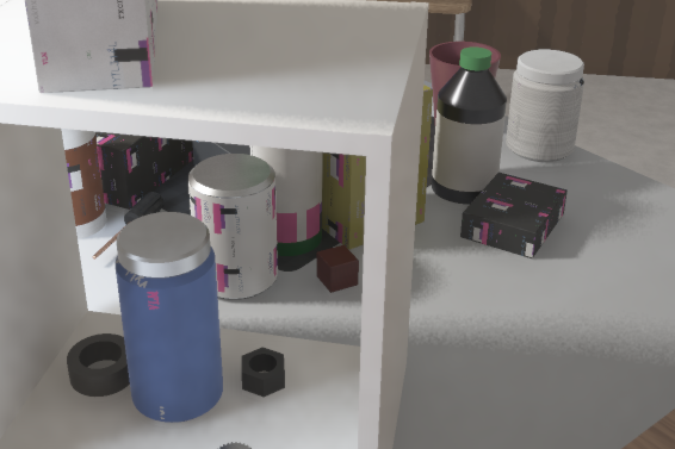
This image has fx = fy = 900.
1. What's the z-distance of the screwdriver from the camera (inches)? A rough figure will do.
35 inches
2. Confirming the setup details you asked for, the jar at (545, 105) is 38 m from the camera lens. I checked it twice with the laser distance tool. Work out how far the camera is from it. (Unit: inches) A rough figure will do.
It looks closer to 38 inches, so I'd double-check that 38 m.
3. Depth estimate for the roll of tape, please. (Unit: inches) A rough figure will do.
26 inches
